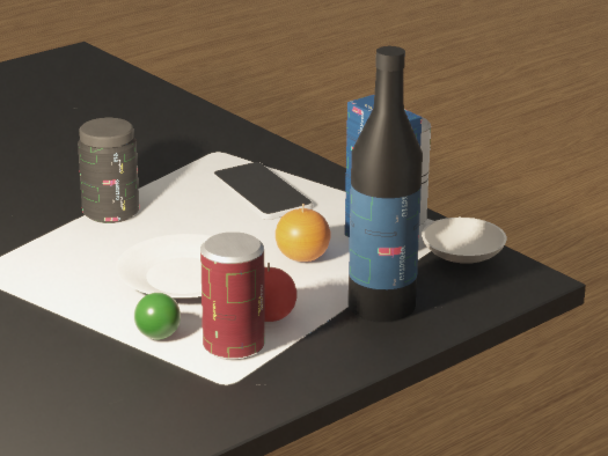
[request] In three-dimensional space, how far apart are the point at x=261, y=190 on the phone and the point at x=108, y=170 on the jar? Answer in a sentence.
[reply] It comes to 0.21 meters.
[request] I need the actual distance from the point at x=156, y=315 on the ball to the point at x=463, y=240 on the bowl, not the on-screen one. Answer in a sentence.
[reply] That's roughly 0.43 meters.
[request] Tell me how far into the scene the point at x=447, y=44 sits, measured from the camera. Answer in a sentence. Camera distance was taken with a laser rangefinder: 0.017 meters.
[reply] That 0.017 meters doesn't fit this picture. I'd estimate 4.52 meters.
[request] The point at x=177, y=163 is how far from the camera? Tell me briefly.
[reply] Looks like 2.02 meters.
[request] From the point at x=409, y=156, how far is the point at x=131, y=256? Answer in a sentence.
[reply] They're about 0.37 meters apart.
